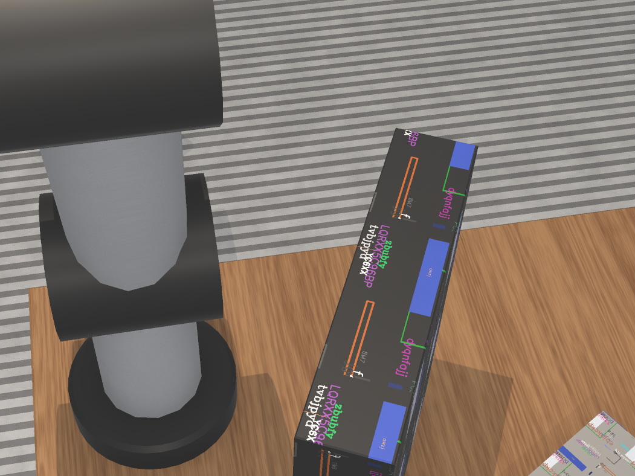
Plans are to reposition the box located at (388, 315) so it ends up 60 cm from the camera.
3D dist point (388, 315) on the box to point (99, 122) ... 19 cm
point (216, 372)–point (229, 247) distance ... 104 cm
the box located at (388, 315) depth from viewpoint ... 61 cm
